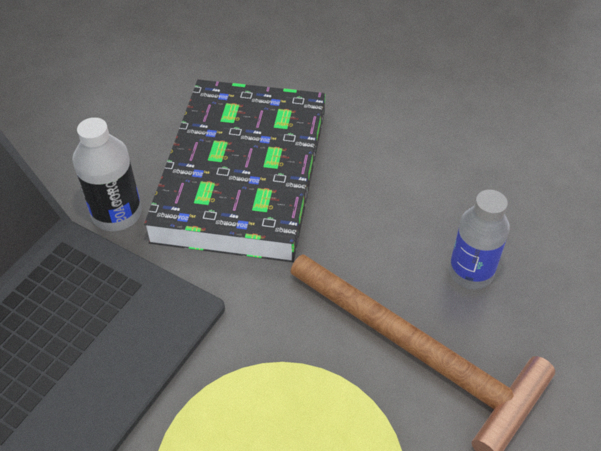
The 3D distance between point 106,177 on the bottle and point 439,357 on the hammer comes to 0.39m.
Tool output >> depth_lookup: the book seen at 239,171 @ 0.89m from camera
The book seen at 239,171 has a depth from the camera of 0.89m.
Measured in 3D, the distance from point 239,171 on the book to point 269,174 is 0.03m.
